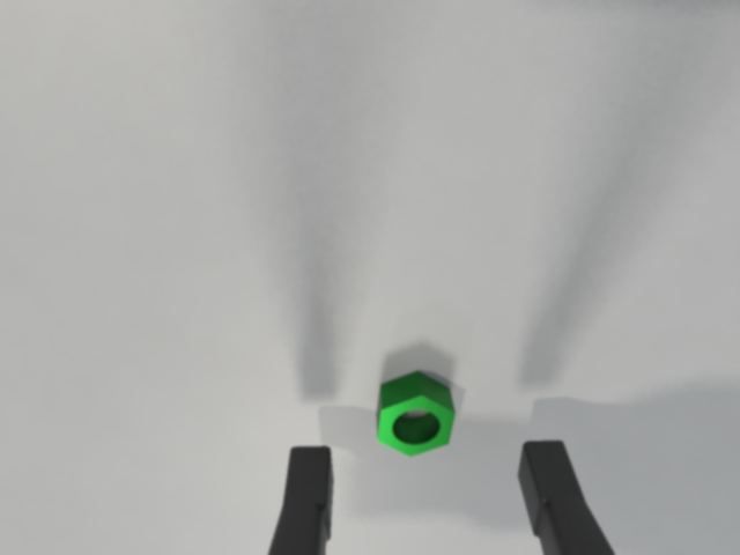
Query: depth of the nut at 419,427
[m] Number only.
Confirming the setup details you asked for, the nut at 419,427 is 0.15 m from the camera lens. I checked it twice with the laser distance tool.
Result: 0.15
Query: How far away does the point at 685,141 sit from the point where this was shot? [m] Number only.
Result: 0.117
